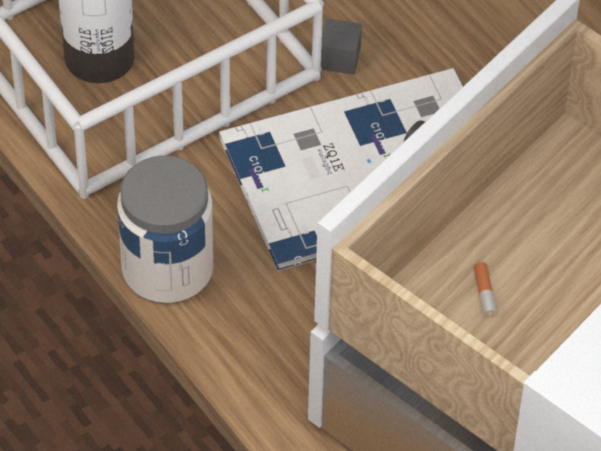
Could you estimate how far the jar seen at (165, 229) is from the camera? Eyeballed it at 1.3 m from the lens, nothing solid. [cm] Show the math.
Real size ≈ 12.2 cm
Opposite edges: (163, 155), (167, 301)
Size in the image = √((167 − 163)² + (301 − 155)²) = 146 px
Focal length ≈ 2720 px
Distance = focal length × real size ÷ size in the image = 2720 × 12.2 ÷ 146 = 227.3 cm
